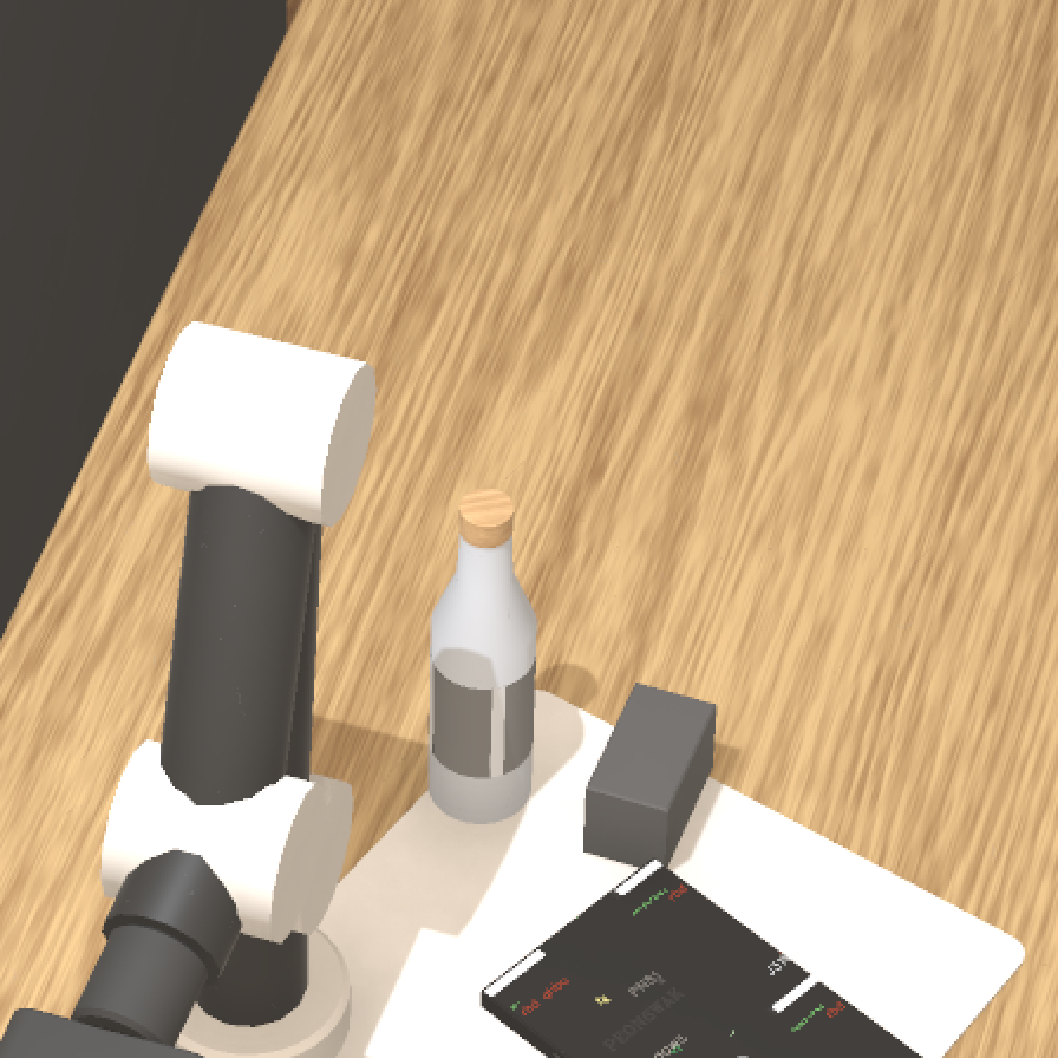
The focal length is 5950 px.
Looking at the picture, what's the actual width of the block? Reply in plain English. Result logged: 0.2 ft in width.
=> 0.2 ft
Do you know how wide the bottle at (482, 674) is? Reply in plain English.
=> 0.2 ft
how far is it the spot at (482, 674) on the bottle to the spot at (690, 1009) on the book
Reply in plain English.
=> Straight line: 0.7 ft.
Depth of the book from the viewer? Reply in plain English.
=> The depth is 10.9 ft.
